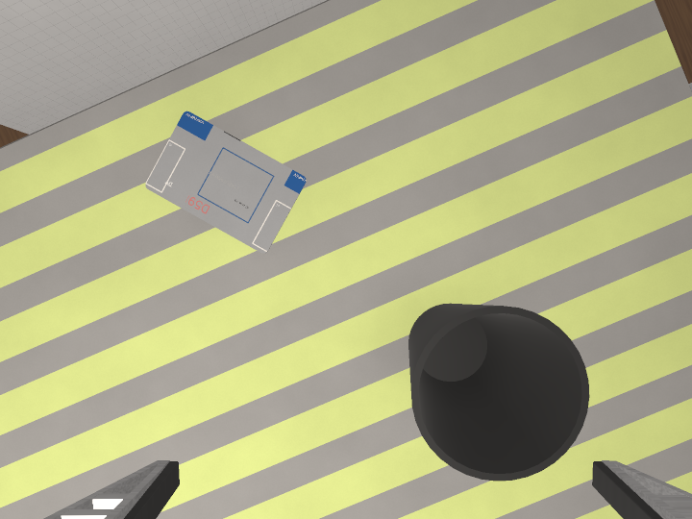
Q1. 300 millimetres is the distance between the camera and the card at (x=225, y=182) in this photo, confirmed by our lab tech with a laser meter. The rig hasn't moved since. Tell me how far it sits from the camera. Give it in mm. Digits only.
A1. 300

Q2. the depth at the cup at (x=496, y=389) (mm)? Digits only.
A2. 265

